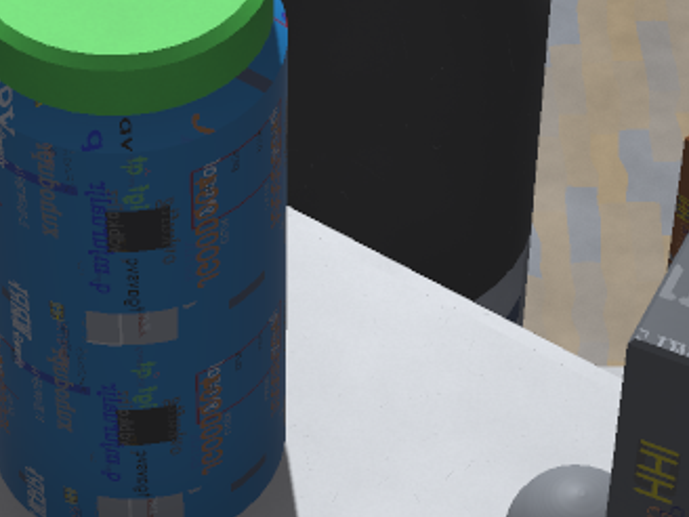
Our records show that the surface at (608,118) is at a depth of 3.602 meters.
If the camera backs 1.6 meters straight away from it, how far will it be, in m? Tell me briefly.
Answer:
That comes to 5.202 meters.
